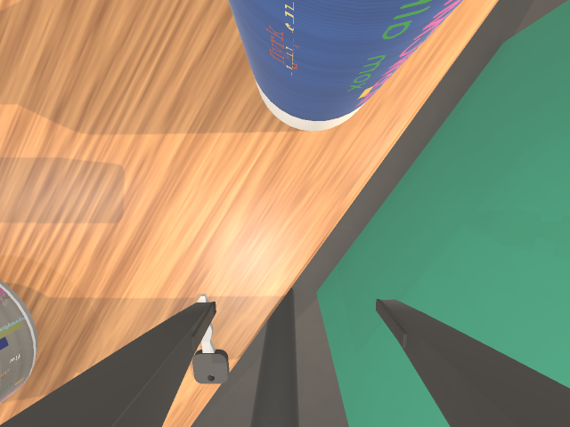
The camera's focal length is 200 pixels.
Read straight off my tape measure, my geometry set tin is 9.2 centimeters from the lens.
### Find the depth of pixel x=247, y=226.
9.7 centimeters

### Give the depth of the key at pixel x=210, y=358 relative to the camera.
10.6 centimeters

